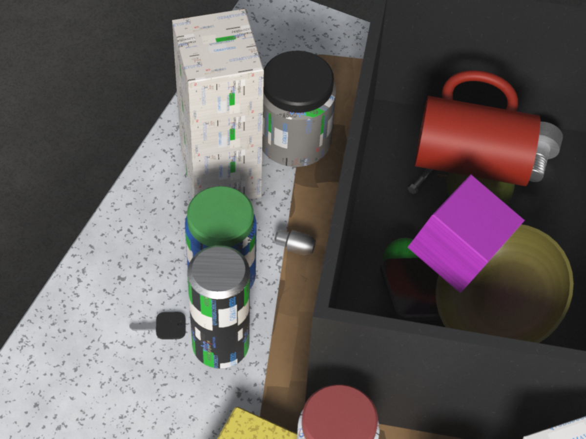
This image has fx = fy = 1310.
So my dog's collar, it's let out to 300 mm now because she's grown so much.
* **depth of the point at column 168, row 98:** 2243 mm
